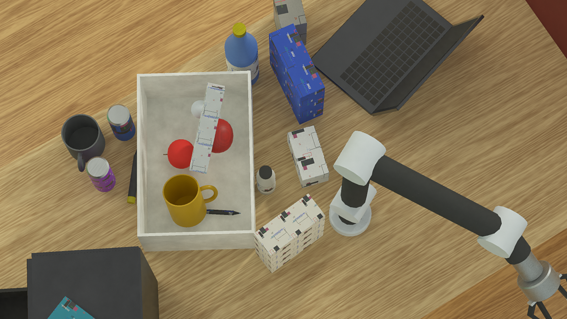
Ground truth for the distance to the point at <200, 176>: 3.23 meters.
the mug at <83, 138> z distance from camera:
3.25 meters.
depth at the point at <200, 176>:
3.23 meters.
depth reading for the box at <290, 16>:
3.18 meters.
